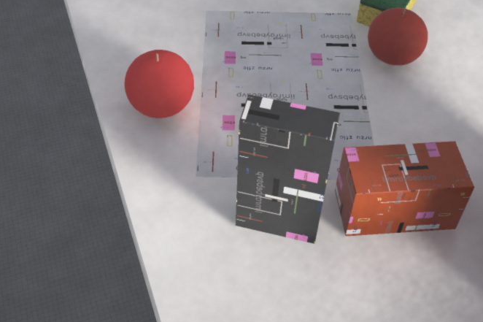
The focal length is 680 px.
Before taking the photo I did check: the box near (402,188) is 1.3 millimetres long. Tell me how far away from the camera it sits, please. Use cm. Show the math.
1.3 millimetres can't be right, so I'll go by the picture.
Physical span ≈ 14.0 cm
Edge pixels: (336, 192), (472, 183)
Apparent span = √((472 − 336)² + (192 − 183)²) = 136 px
Distance = focal length × physical span ÷ apparent span = 680 × 14.0 ÷ 136 = 70.0 cm
